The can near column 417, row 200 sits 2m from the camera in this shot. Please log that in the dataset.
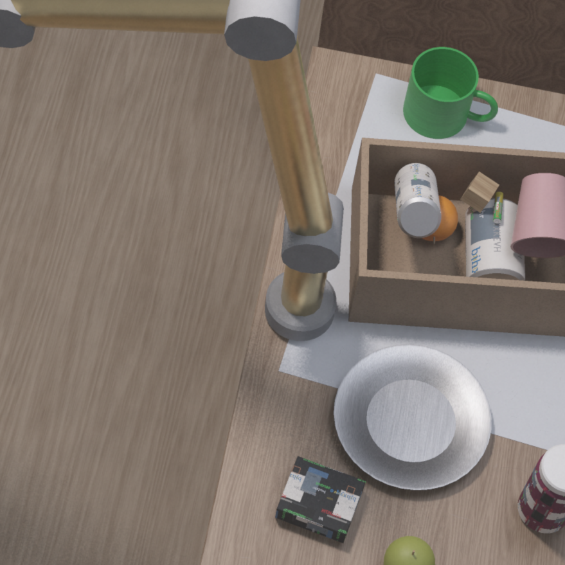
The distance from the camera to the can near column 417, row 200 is 2m.
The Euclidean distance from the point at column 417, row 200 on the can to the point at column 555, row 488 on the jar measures 0.4m.
